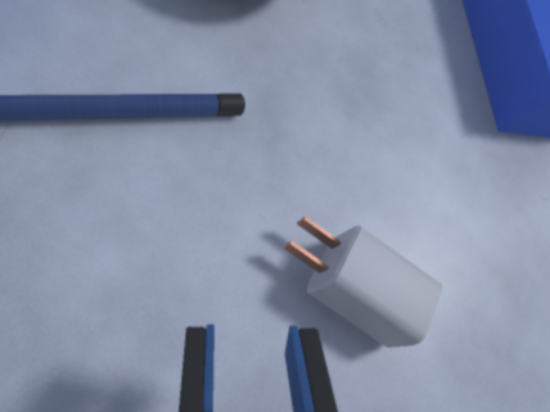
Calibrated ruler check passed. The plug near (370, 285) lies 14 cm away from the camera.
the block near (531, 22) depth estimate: 22 cm
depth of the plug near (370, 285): 14 cm
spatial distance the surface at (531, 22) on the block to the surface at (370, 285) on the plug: 15.9 cm
